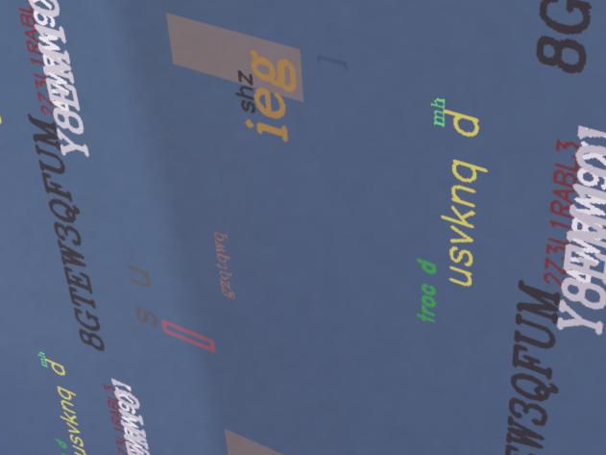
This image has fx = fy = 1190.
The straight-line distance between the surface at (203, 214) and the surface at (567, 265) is 5.9 cm.
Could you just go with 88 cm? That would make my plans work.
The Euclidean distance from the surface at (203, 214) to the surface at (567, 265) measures 5.9 cm.
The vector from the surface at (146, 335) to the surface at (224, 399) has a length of 1.8 cm.
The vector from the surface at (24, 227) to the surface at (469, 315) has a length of 8.7 cm.
